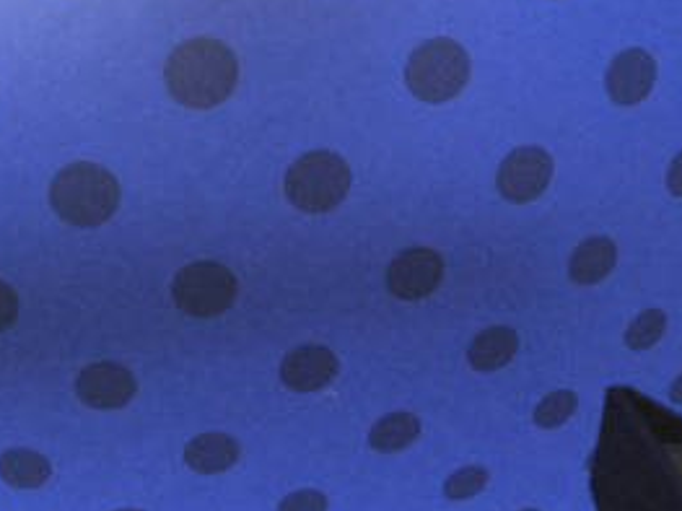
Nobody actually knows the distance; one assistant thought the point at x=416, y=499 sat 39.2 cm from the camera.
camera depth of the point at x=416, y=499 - 21 cm
